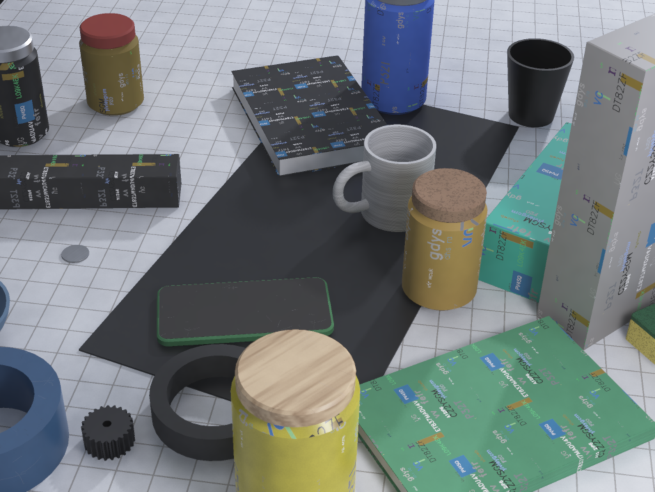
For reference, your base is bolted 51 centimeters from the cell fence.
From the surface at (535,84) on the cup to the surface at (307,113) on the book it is 24.5 centimeters.
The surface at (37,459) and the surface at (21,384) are 7.3 centimeters apart.
